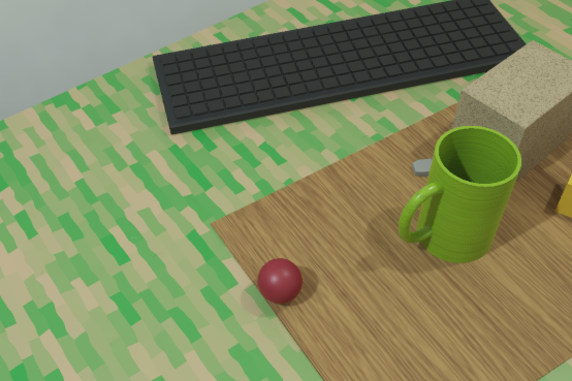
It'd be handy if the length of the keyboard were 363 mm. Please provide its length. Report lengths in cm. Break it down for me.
Distance from the camera ≈ 81.7 cm
Edge pixels: (161, 95), (510, 25)
Size in the image = √((510 − 161)² + (95 − 25)²) = 356 px
Focal length ≈ 690 px
Actual size = distance from the camera × size in the image / focal length = 81.7 × 356 / 690 = 42.2 cm
